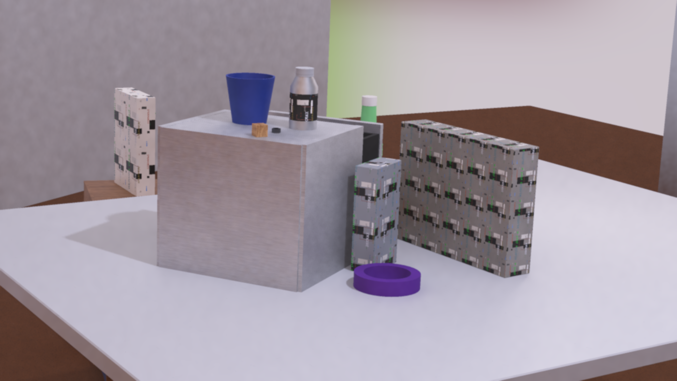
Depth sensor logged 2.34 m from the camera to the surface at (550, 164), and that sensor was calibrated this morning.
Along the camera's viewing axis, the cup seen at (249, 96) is 1.57 m out.
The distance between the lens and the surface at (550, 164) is 2.34 m.
